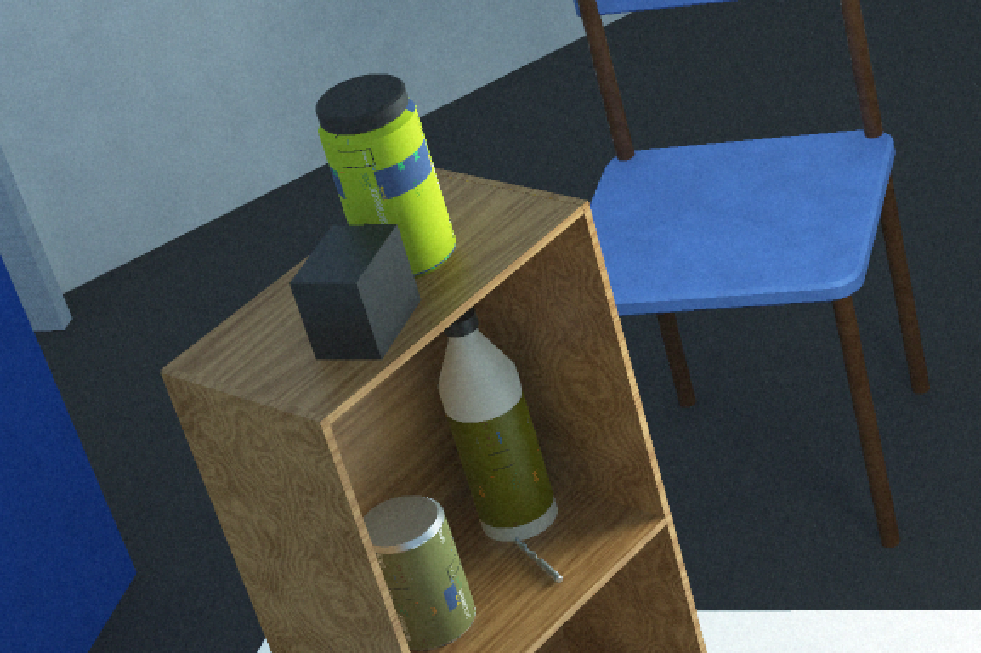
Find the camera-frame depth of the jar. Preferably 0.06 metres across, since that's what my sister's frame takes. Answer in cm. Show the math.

Real size ≈ 7.2 cm
Opposite edges: (338, 193), (430, 163)
Size in the image = √((430 − 338)² + (193 − 163)²) = 97 px
Focal length ≈ 2510 px
Depth = focal length × real size / size in the image = 2510 × 7.2 / 97 = 186.3 cm
